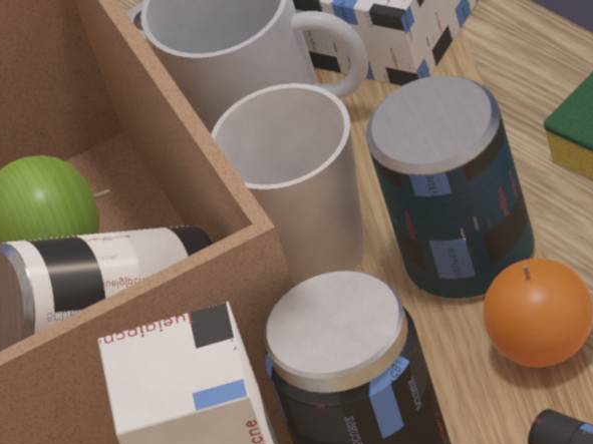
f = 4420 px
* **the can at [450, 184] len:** 0.13m
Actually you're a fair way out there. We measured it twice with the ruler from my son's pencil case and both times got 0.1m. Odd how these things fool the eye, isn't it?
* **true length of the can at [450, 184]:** 0.1m
